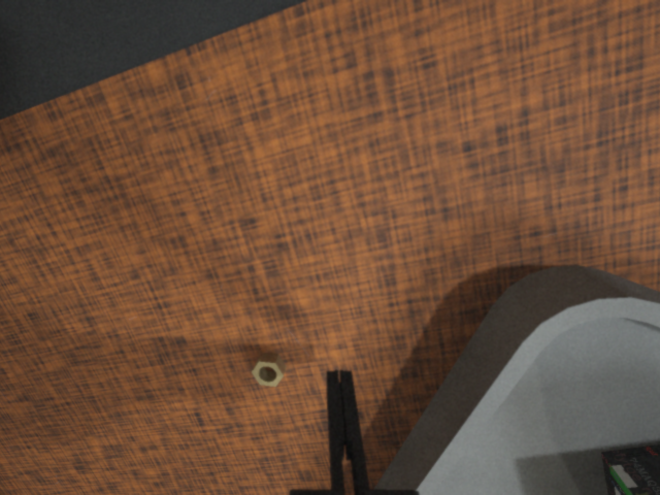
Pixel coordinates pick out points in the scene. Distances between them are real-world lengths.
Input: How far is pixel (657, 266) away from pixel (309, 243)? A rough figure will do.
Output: 12 cm
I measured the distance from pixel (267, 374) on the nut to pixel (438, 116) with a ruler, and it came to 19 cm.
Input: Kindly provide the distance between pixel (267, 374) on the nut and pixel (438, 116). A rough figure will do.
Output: 19 cm
